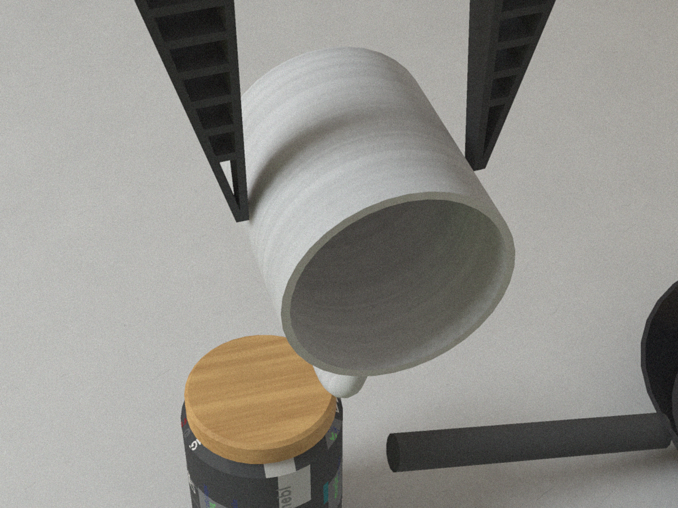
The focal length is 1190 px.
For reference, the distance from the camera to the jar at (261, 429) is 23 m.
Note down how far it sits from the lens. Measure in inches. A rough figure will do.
I think there's been a mix-up: it looks like 23 inches, not 23 m.
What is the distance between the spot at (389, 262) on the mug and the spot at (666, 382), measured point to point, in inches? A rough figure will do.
Roughly 15 inches
